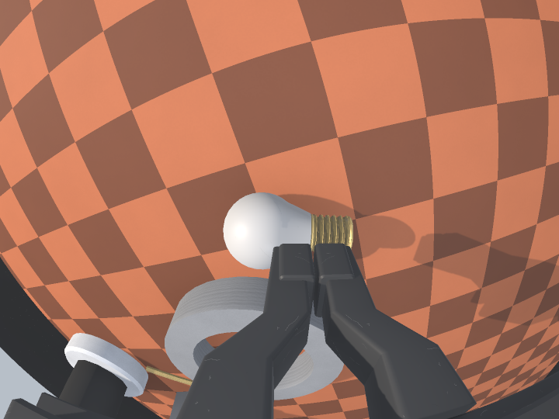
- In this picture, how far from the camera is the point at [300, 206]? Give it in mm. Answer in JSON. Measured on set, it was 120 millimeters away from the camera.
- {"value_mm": 120}
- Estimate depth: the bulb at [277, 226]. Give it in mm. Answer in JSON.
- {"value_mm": 96}
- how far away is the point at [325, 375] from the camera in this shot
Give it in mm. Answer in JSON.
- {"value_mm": 149}
